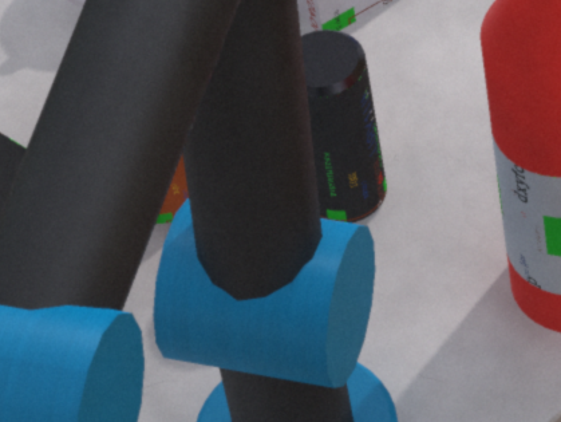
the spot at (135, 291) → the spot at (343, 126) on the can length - 0.18 metres
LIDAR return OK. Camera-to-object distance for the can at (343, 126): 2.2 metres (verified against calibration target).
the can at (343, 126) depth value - 2.2 metres
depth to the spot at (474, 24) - 2.37 metres
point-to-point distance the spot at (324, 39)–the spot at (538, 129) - 0.2 metres
